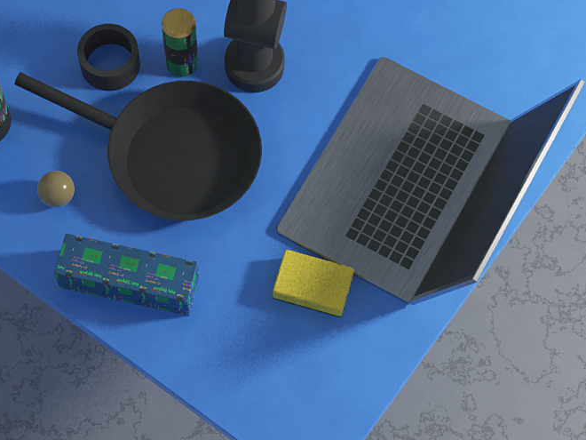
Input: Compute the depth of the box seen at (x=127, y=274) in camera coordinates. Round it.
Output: 199 centimetres
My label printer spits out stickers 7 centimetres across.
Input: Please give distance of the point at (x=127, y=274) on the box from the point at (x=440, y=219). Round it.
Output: 49 centimetres
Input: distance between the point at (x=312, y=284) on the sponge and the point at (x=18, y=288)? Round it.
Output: 91 centimetres
